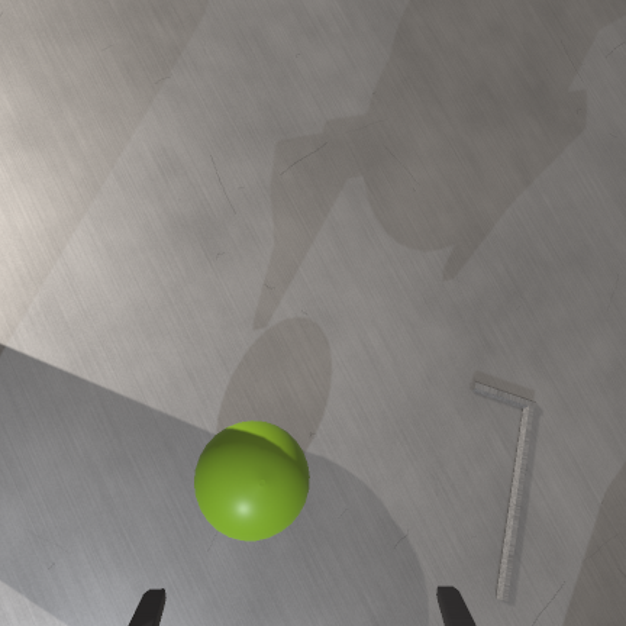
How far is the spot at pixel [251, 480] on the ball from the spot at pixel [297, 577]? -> 0.06 metres
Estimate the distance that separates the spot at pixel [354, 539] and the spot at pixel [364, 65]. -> 0.221 metres
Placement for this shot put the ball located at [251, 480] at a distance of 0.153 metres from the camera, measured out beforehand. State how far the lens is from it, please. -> 0.153 metres
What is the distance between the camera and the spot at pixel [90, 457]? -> 0.178 metres
